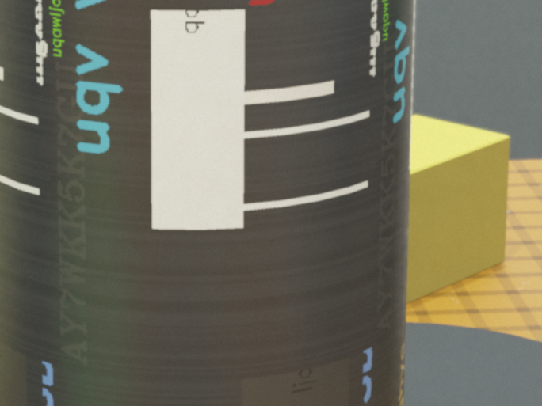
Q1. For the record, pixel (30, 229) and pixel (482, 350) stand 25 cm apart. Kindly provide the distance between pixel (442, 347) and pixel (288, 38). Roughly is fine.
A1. ~26 cm

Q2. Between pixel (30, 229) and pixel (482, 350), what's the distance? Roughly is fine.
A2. 25 cm

